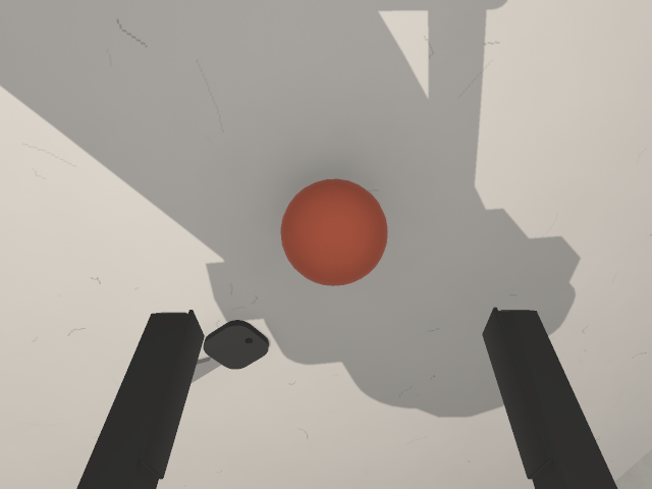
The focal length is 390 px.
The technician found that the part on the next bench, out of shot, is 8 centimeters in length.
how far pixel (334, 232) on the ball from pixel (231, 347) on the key Roughly 10.3 centimeters
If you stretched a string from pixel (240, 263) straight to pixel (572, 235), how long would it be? Roughly 15.8 centimeters
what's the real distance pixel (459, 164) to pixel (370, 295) Roughly 7.5 centimeters
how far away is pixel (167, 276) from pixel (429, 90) Roughly 13.2 centimeters
